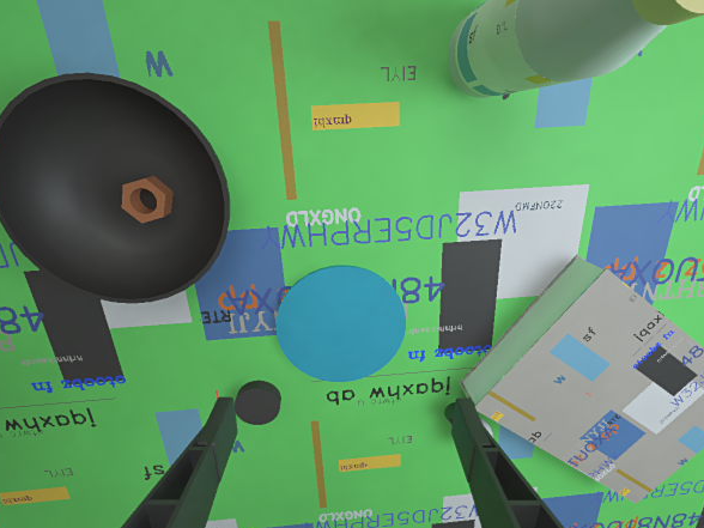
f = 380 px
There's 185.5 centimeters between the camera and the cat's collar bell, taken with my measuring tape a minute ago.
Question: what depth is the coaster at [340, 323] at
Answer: Approx. 29.6 centimeters

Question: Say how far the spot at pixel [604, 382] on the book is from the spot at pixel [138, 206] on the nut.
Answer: Approx. 37 centimeters

